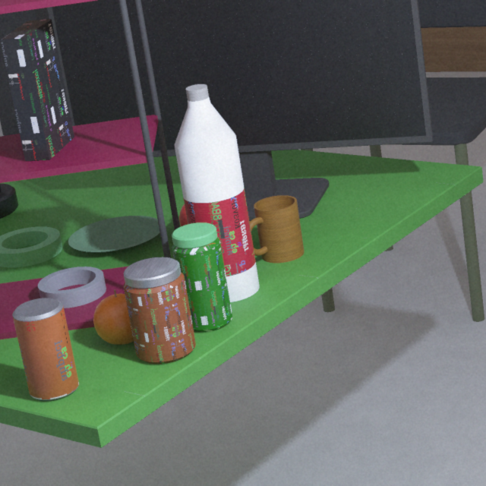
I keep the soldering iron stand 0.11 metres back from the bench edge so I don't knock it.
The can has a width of 0.06 metres.
